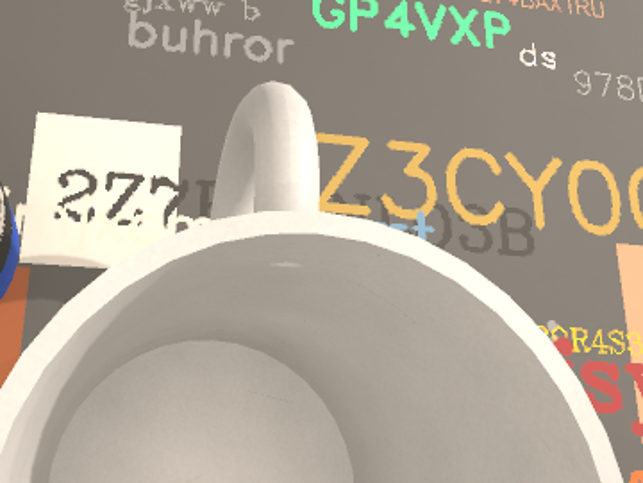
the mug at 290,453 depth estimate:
18 cm
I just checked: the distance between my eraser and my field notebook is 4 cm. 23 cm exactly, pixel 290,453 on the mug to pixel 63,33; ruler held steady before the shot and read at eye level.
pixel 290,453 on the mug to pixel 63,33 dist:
23 cm
